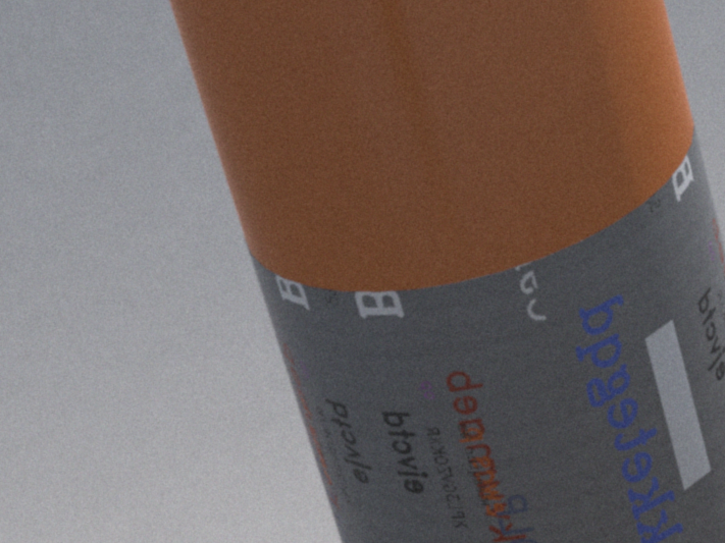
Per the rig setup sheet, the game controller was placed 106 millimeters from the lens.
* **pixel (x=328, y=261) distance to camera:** 583 millimeters.
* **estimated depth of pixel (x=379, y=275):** 579 millimeters.
